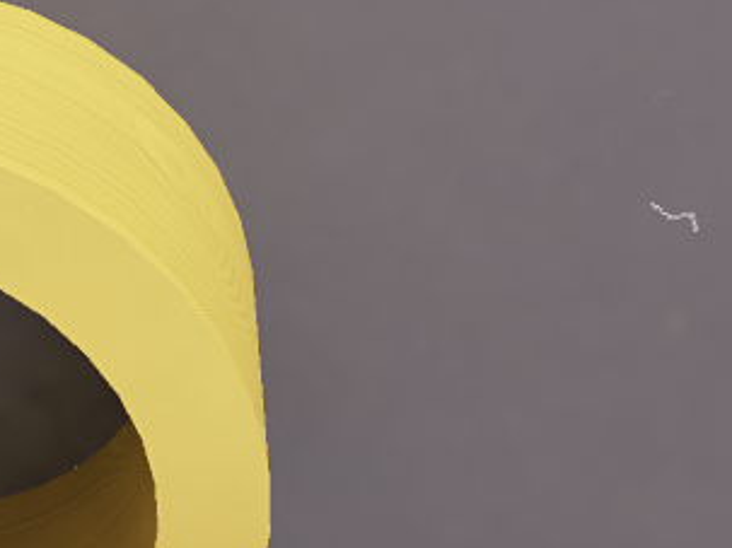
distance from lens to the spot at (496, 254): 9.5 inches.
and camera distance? 9.5 inches
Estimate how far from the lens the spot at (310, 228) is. 9.2 inches
